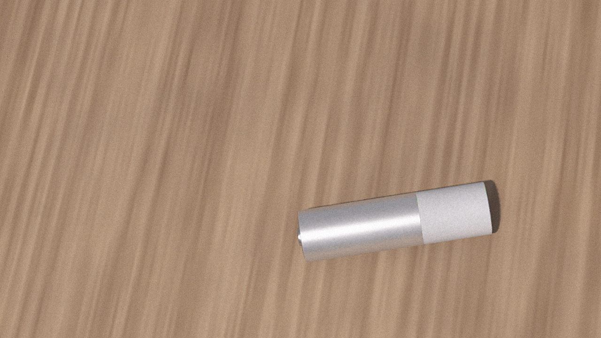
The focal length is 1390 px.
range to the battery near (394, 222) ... 47.2 centimetres
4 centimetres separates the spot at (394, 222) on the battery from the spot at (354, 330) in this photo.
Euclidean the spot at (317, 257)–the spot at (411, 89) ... 7.4 centimetres
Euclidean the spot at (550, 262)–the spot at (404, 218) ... 5.3 centimetres
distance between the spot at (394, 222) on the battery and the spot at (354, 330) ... 4 centimetres
